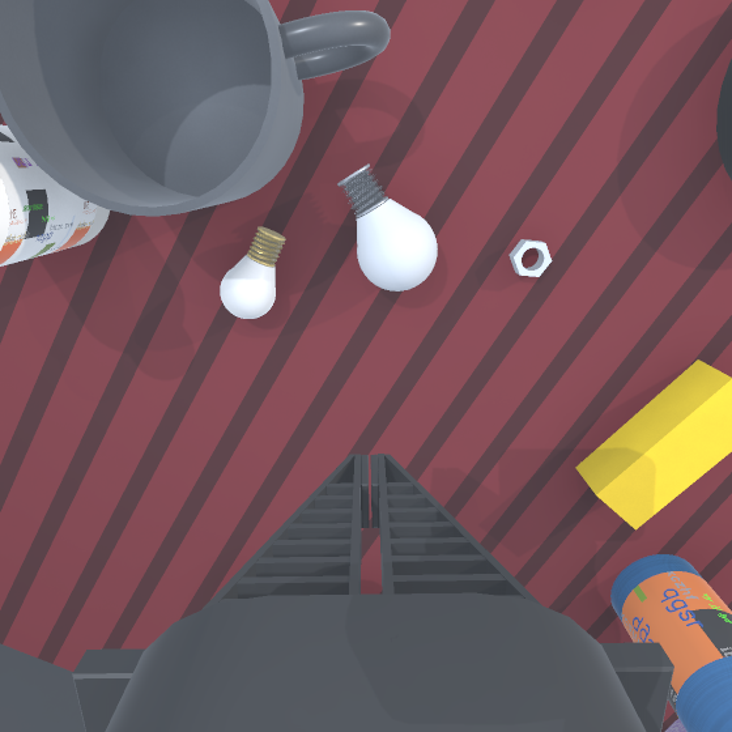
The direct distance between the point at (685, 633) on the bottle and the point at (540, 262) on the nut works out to 20.2 centimetres.
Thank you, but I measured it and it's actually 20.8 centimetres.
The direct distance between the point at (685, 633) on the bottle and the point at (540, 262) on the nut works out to 20.8 centimetres.
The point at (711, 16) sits 24.3 centimetres from the camera.
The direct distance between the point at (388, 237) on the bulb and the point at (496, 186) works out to 6.7 centimetres.
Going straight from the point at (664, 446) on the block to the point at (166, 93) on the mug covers 29.3 centimetres.
